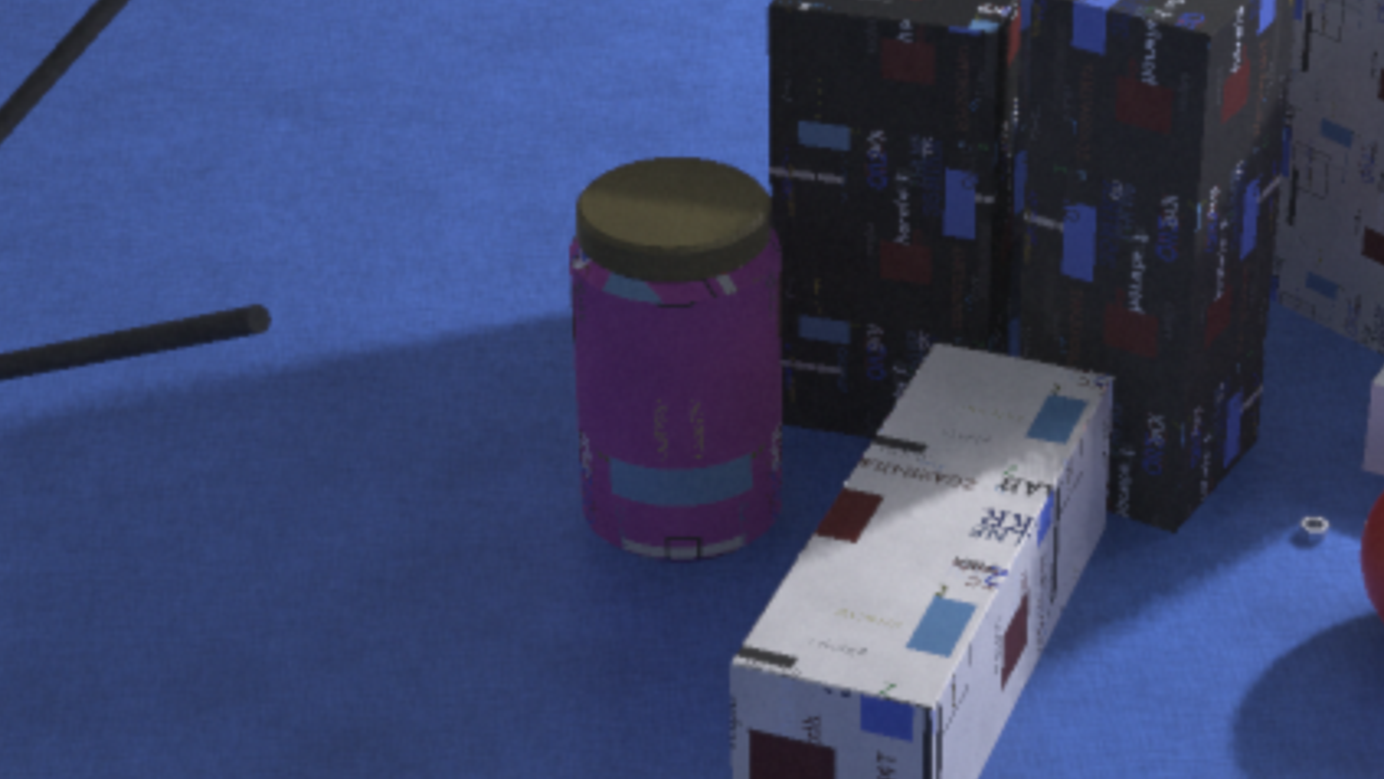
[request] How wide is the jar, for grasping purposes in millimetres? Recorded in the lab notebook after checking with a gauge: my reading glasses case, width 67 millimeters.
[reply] 74 millimeters
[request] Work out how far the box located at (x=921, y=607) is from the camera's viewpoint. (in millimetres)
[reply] 1046 millimeters
